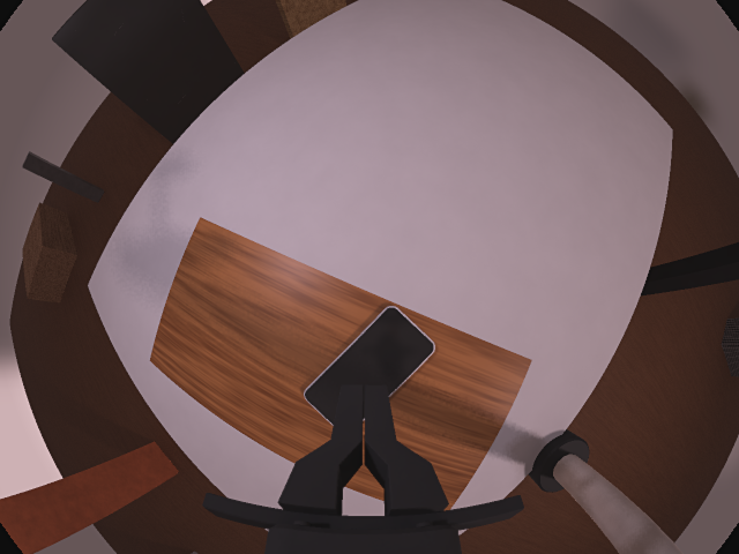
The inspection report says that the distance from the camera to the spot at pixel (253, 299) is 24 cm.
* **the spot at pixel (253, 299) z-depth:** 24 cm
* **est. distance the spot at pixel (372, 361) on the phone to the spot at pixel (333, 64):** 35.1 cm
